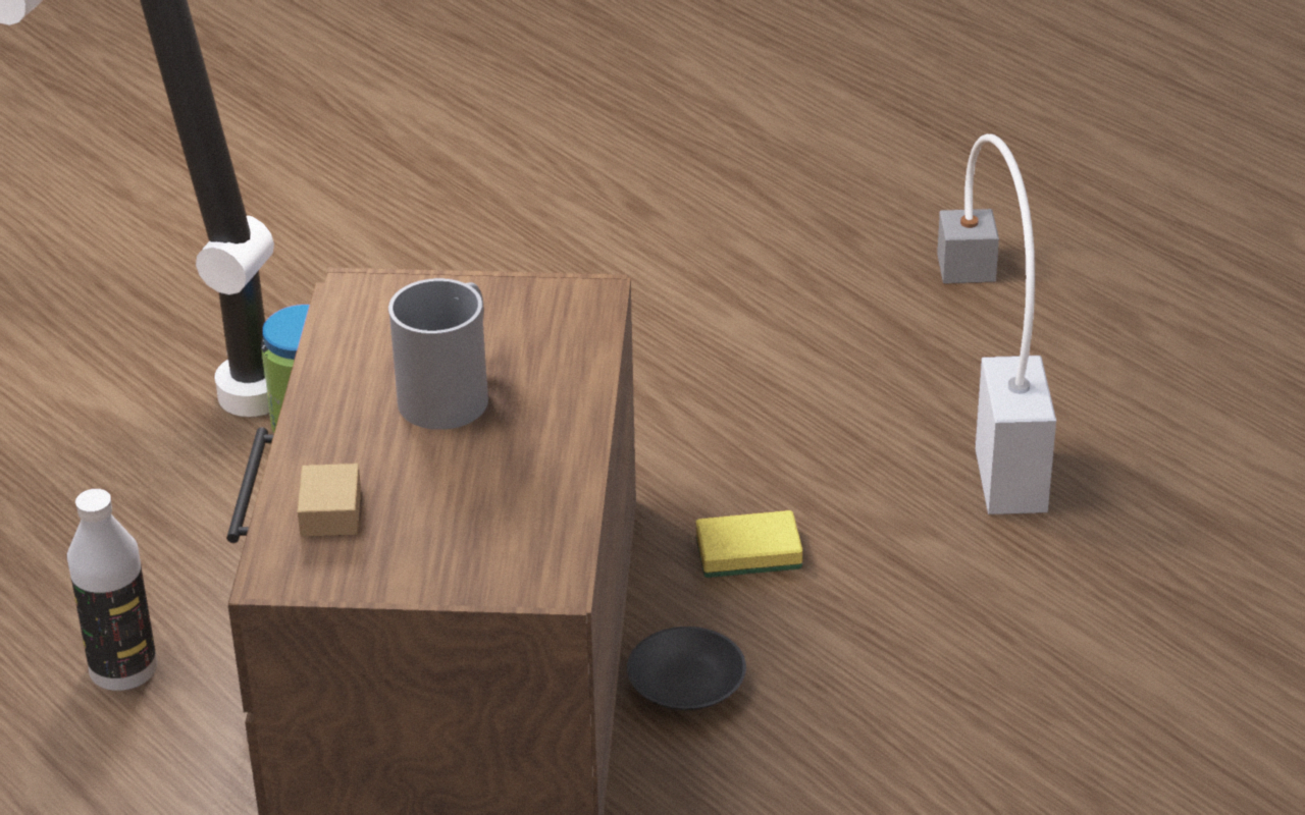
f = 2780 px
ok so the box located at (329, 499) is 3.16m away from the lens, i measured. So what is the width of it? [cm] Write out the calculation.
Distance from the camera ≈ 316.0 cm (from the question)
Endpoints: (299, 501), (359, 499)
Size in the image = √((359 − 299)² + (501 − 499)²) = 60 px
Actual size = distance from the camera × size in the image / focal length = 316.0 × 60 / 2780 = 6.8 cm
